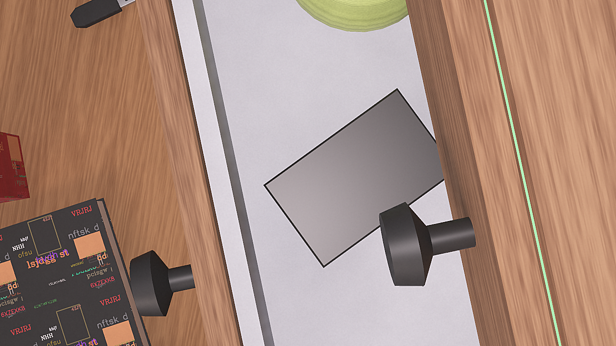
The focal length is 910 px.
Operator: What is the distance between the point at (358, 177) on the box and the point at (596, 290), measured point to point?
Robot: about 143 mm
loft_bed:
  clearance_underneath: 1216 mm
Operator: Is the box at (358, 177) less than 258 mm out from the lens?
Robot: no
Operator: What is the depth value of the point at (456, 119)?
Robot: about 279 mm
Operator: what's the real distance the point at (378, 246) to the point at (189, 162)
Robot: about 108 mm
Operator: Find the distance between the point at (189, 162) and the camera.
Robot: about 342 mm
